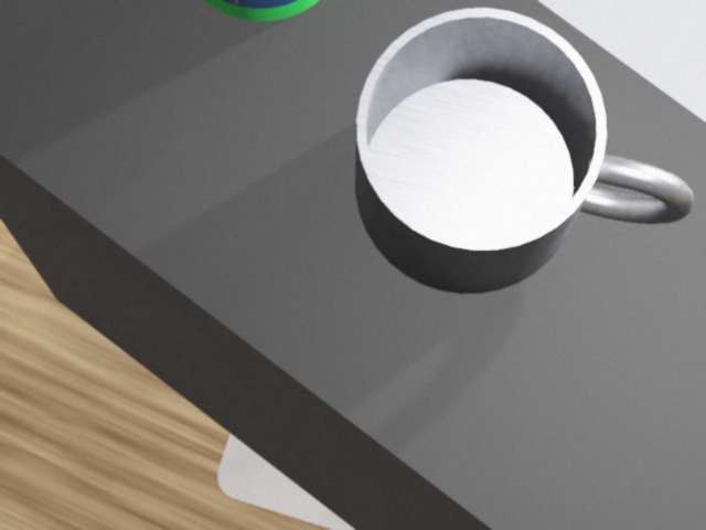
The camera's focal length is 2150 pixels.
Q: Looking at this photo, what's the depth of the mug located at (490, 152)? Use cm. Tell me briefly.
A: 79.9 cm or so.
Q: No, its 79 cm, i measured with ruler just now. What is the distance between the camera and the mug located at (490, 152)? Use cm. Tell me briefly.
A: That's given as 79 cm.
